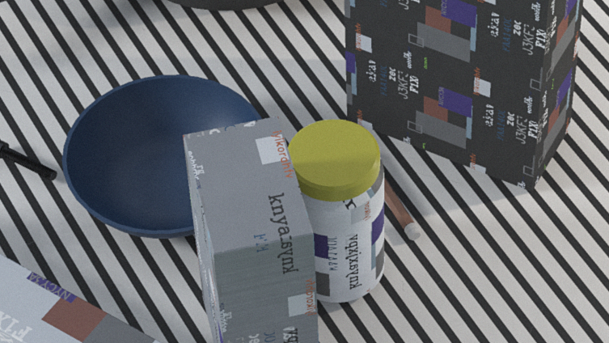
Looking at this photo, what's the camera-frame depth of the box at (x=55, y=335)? approx. 1280 millimetres
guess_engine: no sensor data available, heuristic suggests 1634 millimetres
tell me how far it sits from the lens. approx. 1280 millimetres
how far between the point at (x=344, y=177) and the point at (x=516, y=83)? approx. 149 millimetres
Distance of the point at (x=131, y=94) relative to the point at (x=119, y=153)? approx. 43 millimetres
